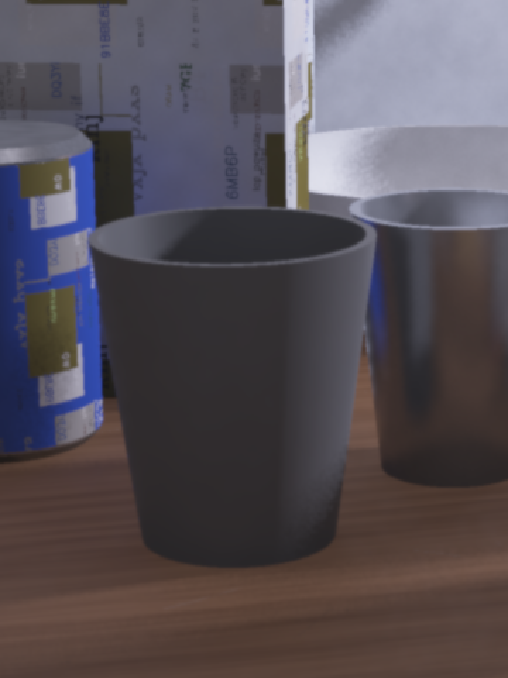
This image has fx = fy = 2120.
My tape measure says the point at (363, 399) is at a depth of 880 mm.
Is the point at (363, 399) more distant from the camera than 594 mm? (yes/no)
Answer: yes
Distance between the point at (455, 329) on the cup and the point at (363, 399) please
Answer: It comes to 140 mm.
